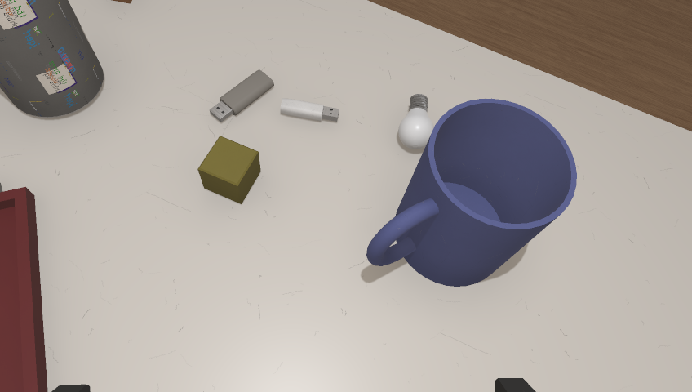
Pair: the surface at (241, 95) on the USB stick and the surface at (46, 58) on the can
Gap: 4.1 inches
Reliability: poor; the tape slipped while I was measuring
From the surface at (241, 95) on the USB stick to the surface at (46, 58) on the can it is 5 inches.
